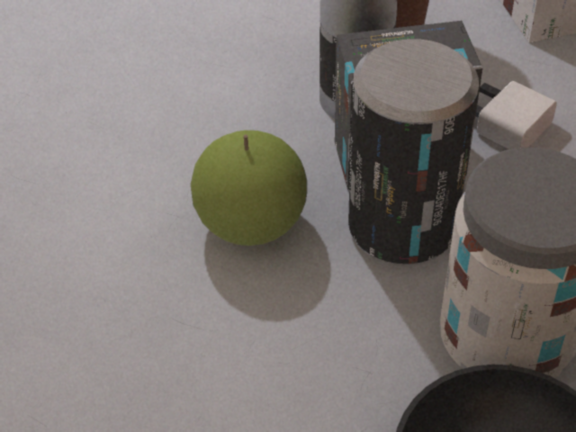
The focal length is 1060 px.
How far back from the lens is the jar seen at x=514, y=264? ~49.7 cm
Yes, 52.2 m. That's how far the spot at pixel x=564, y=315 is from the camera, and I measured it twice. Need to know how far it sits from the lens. It looks closer to 52.2 cm, so I'd double-check that 52.2 m.
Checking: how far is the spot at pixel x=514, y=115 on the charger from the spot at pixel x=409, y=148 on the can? ~15.6 cm
